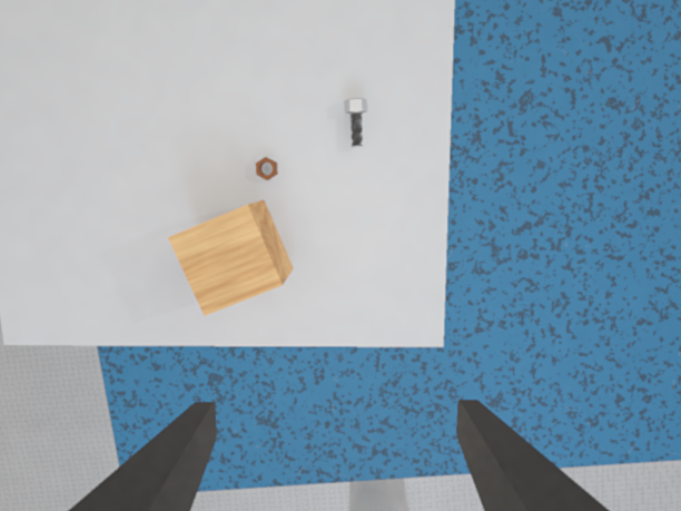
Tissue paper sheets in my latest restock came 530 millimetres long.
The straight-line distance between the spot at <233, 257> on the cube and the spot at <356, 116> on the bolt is 143 millimetres.
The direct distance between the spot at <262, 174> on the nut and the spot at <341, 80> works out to 96 millimetres.
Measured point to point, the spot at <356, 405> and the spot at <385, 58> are 290 millimetres apart.
